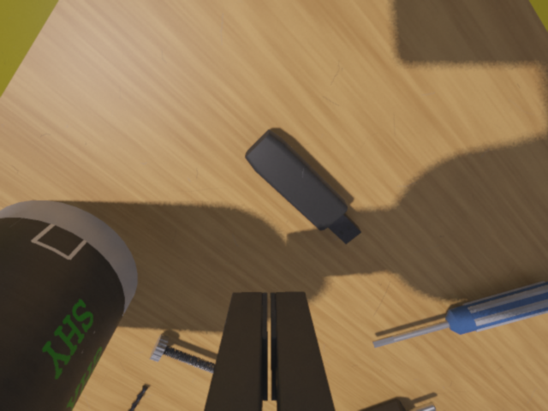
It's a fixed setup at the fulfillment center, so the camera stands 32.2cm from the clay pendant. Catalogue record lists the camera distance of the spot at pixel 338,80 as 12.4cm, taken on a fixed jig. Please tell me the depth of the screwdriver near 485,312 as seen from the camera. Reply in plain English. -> It's 16cm away.
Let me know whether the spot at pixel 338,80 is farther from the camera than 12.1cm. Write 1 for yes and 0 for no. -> 1
